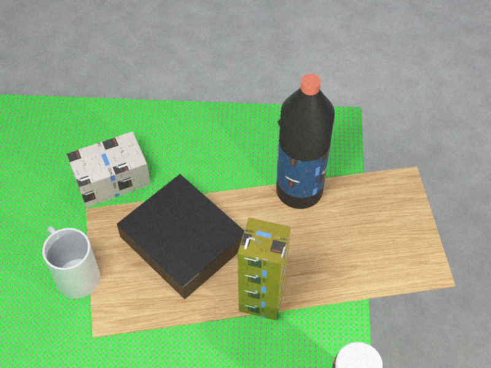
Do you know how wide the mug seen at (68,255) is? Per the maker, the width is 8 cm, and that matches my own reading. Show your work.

Real size ≈ 8.0 cm, as given
So the width is 8.0 cm.
